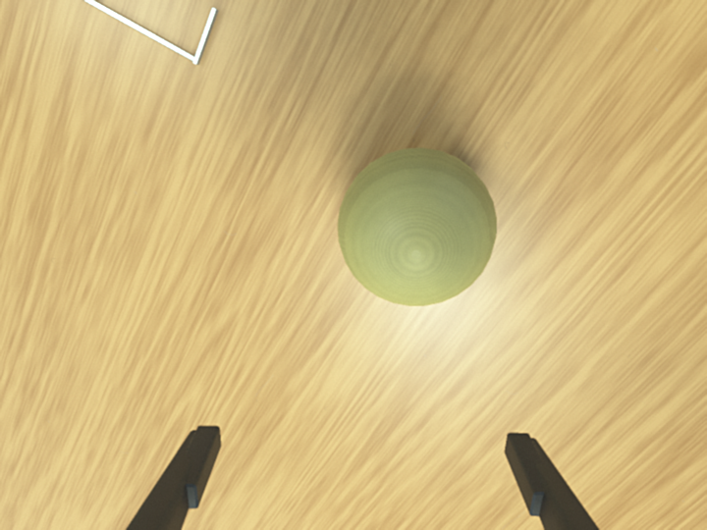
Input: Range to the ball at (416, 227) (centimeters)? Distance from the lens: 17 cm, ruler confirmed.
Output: 17 cm
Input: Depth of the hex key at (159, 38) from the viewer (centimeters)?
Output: 21.7 cm
